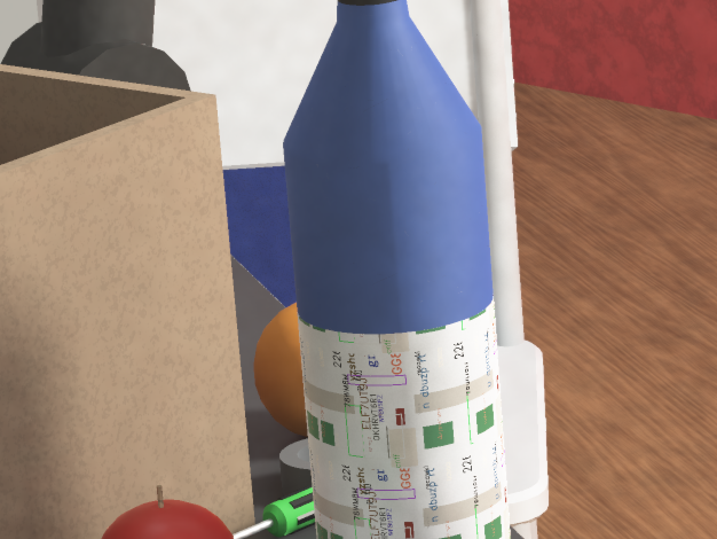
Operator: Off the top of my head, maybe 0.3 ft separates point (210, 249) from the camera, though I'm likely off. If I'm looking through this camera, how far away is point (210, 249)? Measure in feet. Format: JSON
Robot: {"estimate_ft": 6.1}
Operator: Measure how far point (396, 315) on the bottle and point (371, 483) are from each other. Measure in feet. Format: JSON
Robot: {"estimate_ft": 0.3}
